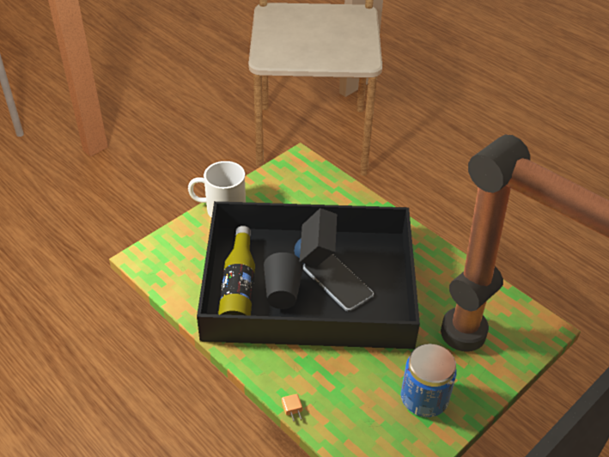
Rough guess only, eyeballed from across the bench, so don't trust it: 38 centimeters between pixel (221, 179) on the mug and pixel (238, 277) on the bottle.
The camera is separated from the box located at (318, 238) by 150 centimeters.
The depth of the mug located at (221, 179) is 173 centimeters.
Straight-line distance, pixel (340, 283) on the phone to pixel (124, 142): 171 centimeters.
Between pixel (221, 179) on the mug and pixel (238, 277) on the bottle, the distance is 29 centimeters.
